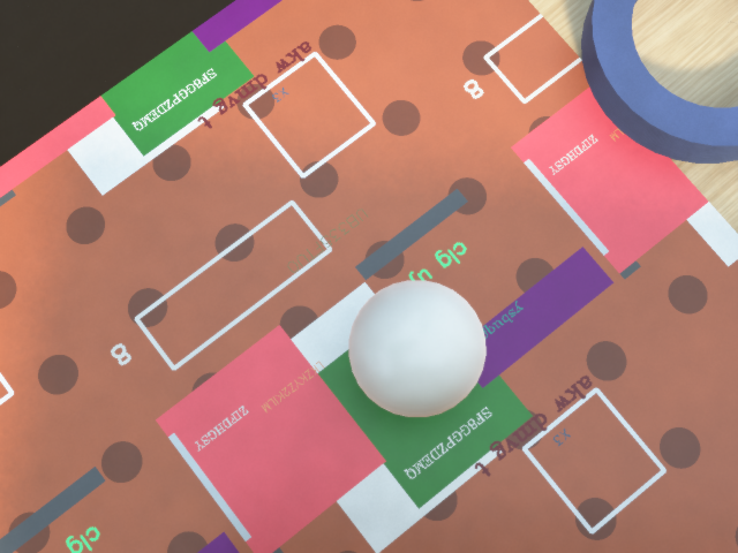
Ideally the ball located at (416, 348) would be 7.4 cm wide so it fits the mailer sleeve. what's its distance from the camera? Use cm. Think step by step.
Actual span ≈ 5.4 cm
Edges: (349, 348), (484, 348)
Span in the image = 484 − 349 = 135 px
Focal length ≈ 1020 px
Distance from the camera = focal length × actual span / span in the image = 1020 × 5.4 / 135 = 40.8 cm
